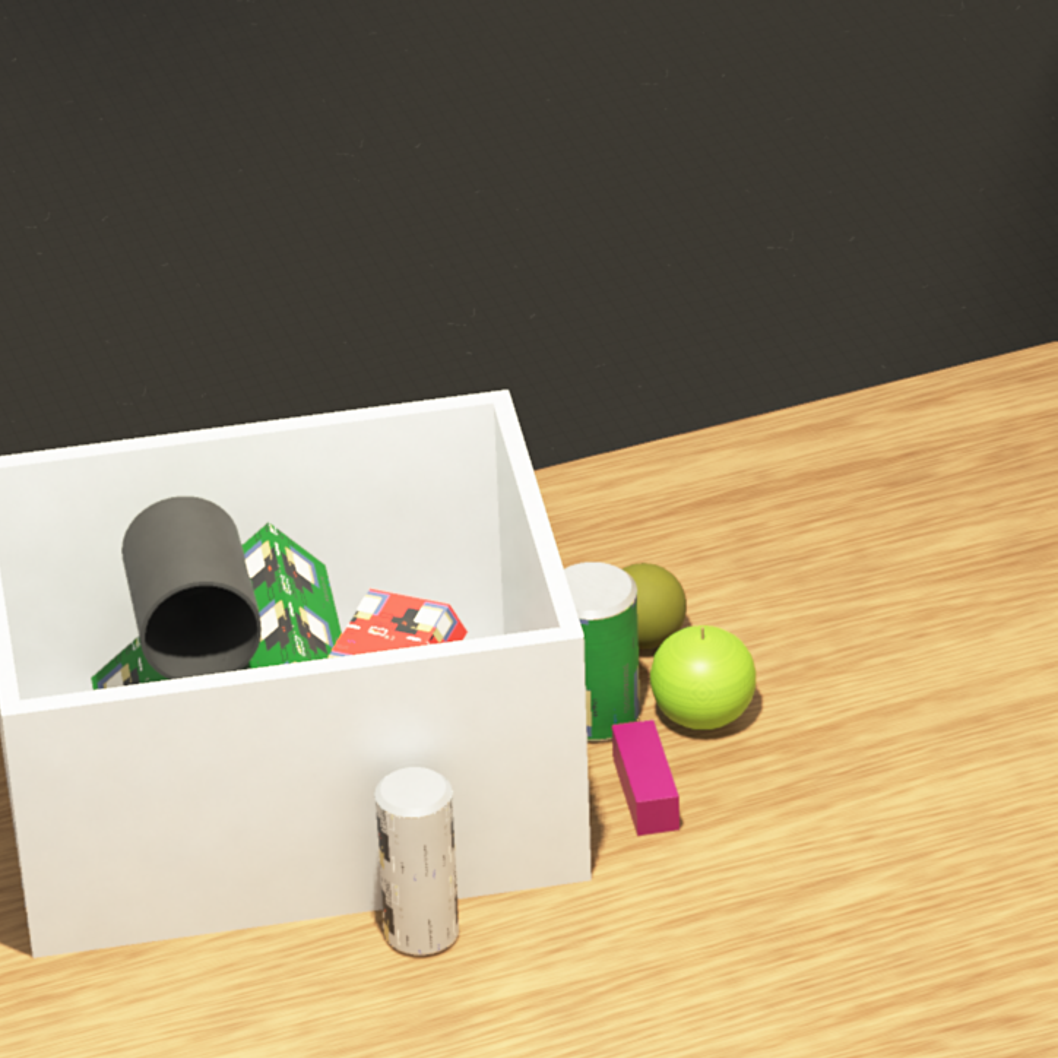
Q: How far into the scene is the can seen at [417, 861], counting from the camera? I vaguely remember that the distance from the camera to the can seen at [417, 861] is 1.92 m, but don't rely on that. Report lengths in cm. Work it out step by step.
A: True size ≈ 5.2 cm
Edge pixels: (380, 863), (454, 859)
Apparent size = √((454 − 380)² + (863 − 859)²) = 74 px
Focal length ≈ 4820 px
Depth = focal length × true size / apparent size = 4820 × 5.2 / 74 = 338.7 cm
